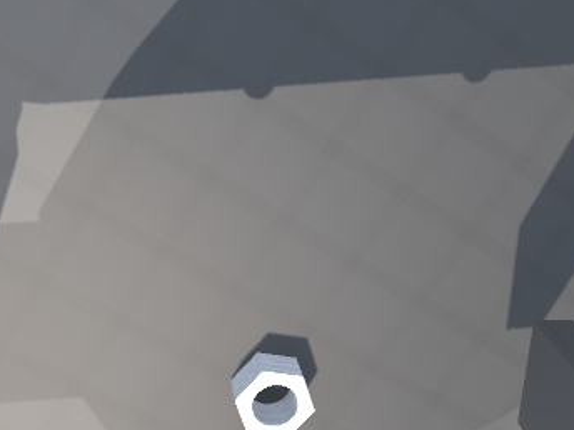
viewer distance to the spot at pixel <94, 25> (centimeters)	10
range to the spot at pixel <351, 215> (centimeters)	12
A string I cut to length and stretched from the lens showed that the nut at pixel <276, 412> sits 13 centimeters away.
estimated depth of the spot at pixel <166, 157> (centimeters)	11
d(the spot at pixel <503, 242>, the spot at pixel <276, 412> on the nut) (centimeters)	5
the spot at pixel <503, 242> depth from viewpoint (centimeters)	13
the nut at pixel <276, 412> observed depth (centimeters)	13
